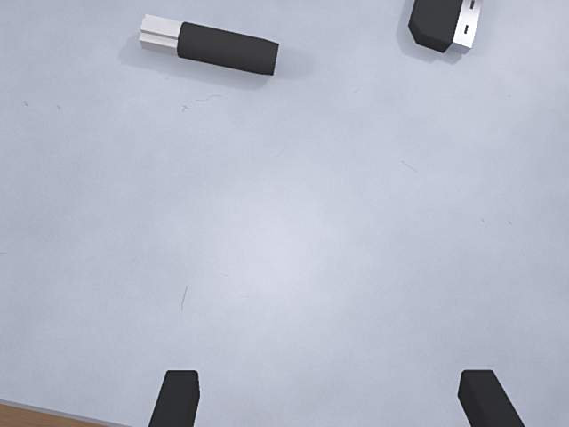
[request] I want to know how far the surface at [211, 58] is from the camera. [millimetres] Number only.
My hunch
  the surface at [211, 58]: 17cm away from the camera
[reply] 191
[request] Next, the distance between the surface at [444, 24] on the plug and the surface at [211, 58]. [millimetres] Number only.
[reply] 102
